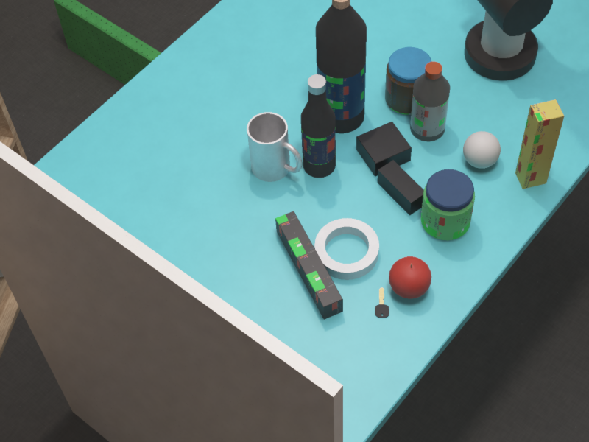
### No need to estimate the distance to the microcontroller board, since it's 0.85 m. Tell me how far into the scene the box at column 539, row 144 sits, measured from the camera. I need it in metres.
1.83

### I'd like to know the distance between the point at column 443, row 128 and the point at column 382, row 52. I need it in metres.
0.23

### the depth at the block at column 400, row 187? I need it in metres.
1.9

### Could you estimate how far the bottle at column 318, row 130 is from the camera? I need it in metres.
1.86

